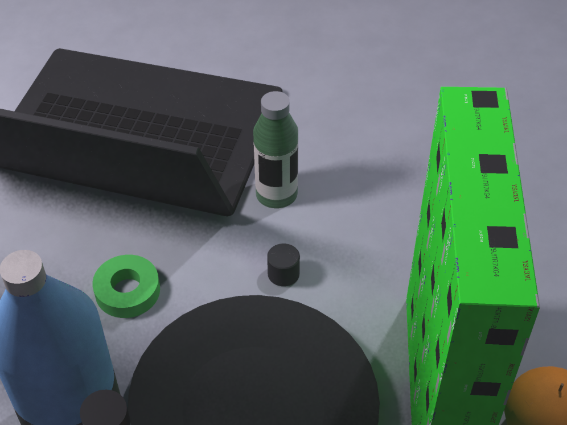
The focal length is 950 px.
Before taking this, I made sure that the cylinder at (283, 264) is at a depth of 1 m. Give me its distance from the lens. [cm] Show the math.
Depth = 100.0 cm, as given
So the depth is 100.0 cm.
